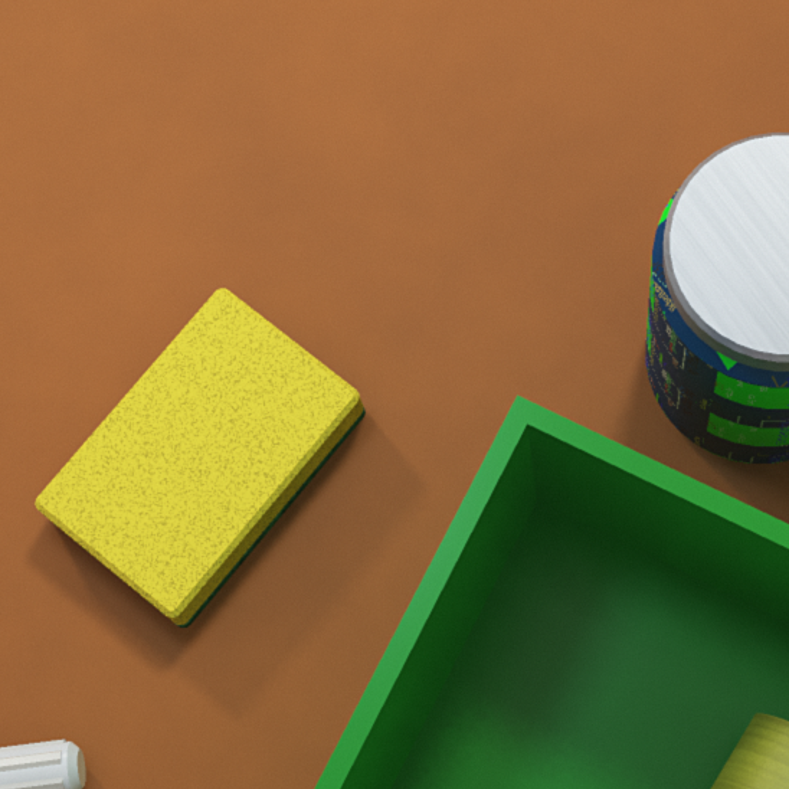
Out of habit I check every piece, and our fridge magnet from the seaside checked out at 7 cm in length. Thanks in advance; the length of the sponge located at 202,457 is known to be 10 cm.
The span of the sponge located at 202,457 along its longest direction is 10 cm.
